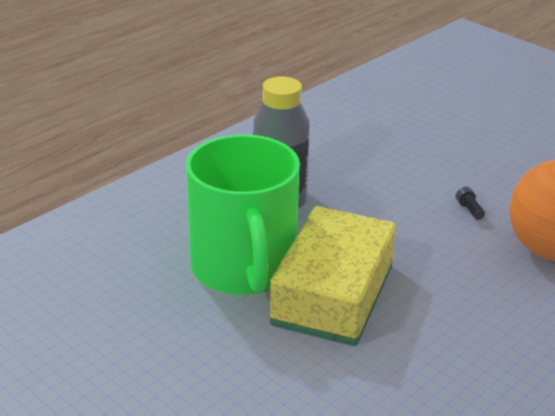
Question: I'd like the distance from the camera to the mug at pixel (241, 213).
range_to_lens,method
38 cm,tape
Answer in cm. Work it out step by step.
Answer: Distance from the camera = 38.0 cm, as given
No estimate is needed, so the answer is 38.0 cm.
